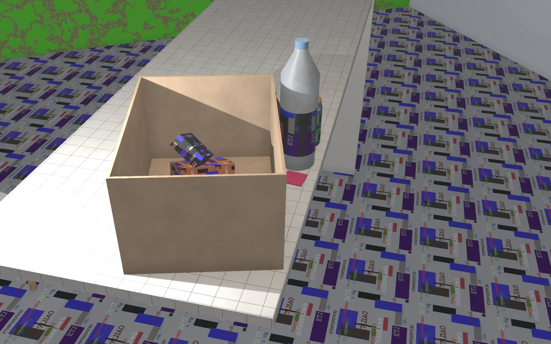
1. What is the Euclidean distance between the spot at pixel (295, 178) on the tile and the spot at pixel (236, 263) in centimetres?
33 cm
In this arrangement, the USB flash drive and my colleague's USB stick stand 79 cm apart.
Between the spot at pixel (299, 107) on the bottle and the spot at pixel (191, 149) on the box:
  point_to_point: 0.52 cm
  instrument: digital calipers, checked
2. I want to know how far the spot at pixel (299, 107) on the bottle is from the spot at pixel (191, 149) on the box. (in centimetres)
I think there's been a mix-up: it looks like 28.1 cm, not 0.52 cm.
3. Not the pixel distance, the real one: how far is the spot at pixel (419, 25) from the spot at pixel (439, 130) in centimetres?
186.4 cm
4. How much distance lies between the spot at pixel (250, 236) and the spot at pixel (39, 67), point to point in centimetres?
357.3 cm
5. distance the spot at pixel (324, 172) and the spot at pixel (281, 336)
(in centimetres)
112.1 cm
